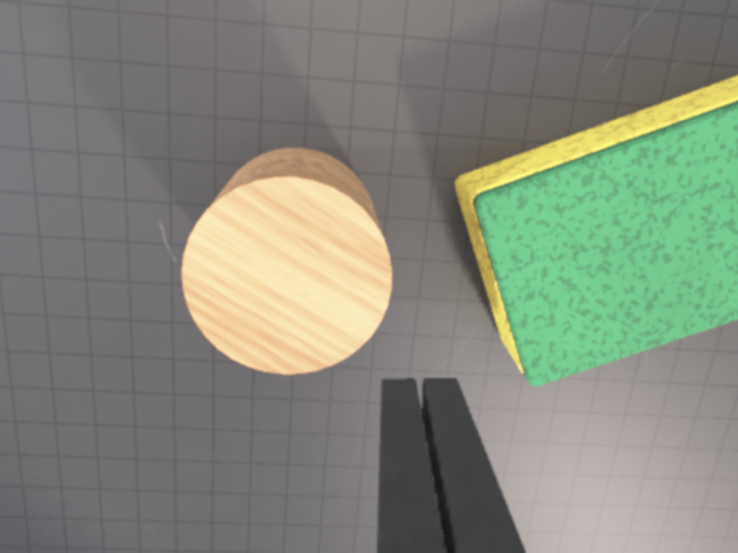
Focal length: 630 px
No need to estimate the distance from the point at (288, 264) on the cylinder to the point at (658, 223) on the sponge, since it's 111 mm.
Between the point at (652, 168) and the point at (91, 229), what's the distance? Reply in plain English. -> From the point at (652, 168) to the point at (91, 229) it is 180 mm.
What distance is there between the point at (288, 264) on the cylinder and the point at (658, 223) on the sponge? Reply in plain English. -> As the crow flies, the point at (288, 264) on the cylinder to the point at (658, 223) on the sponge is 111 mm.
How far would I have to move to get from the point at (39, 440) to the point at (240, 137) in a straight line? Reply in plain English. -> The segment joining the point at (39, 440) and the point at (240, 137) has a length of 140 mm.
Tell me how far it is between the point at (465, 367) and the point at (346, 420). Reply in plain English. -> In the real scene, the point at (465, 367) and the point at (346, 420) are separated by 50 mm, point to point.
